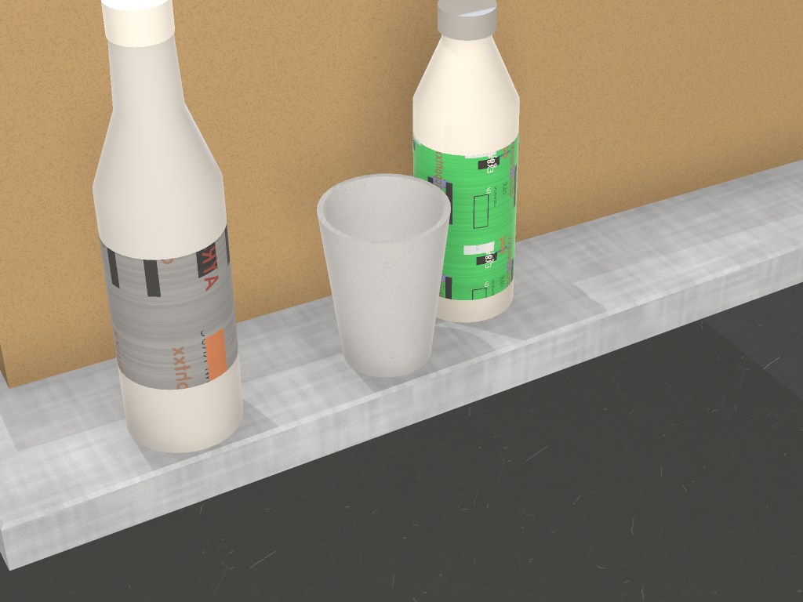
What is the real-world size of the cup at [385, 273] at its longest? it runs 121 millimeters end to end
121 millimeters.

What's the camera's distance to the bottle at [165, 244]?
824 millimeters.

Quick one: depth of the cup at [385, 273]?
905 millimeters.

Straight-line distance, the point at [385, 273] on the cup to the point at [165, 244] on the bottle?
141 millimeters.

